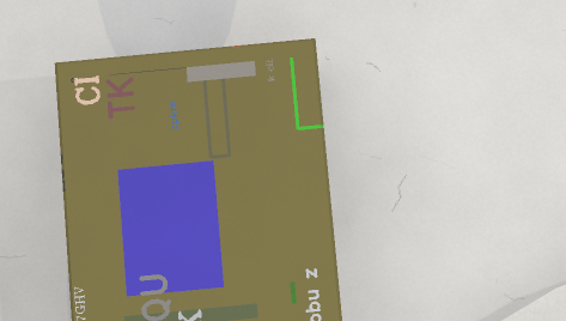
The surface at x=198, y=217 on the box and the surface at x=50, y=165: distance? About 57 millimetres.
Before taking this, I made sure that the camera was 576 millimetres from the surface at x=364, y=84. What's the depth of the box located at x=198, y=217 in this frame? About 540 millimetres.
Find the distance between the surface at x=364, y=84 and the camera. 576 millimetres.
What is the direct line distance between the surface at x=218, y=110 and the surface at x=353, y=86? About 48 millimetres.
